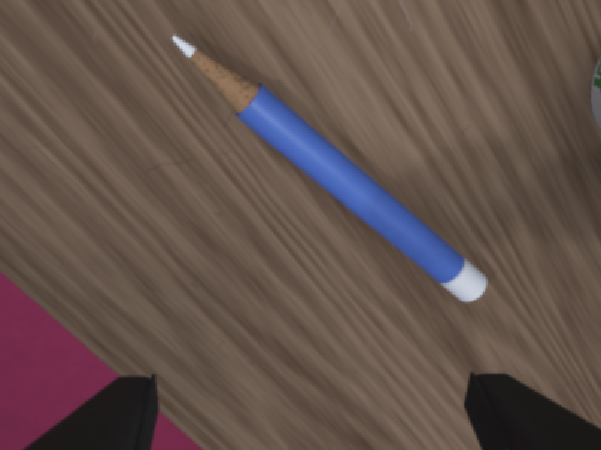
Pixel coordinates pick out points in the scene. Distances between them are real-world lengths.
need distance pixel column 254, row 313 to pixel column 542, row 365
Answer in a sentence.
It's about 12.5 cm.

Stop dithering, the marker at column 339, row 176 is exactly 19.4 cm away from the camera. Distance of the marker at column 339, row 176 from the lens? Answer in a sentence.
The answer is 19.4 cm.

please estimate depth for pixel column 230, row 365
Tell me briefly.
24.8 cm.

